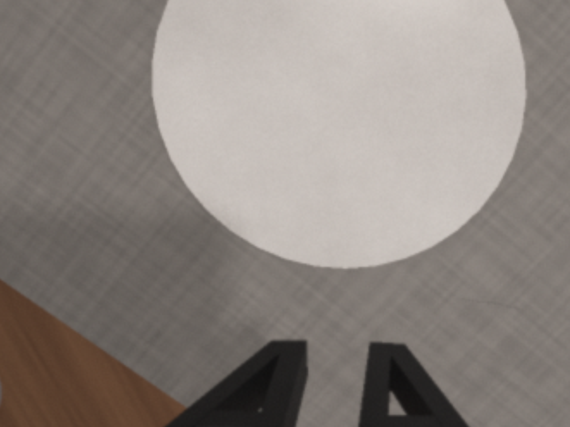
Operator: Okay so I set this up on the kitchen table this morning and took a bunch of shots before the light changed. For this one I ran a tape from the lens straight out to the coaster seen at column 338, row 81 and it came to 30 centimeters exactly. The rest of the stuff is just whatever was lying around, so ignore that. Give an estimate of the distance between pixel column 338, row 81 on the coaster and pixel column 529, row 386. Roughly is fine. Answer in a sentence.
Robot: The direct distance between pixel column 338, row 81 on the coaster and pixel column 529, row 386 works out to 15 centimeters.
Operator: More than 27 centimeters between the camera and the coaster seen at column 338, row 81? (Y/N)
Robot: Y
